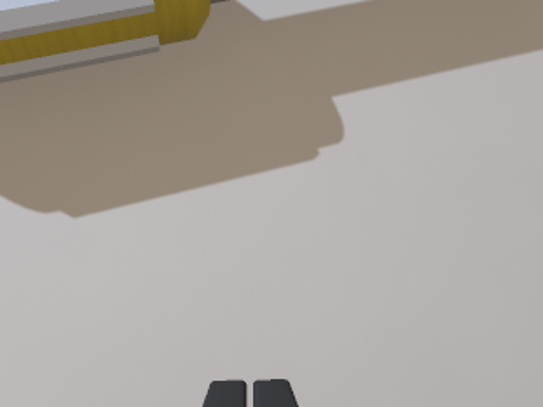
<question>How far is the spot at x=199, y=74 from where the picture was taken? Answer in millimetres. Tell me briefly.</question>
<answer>120 mm from the camera.</answer>
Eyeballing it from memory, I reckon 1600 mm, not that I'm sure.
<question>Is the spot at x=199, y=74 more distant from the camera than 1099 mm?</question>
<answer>no</answer>
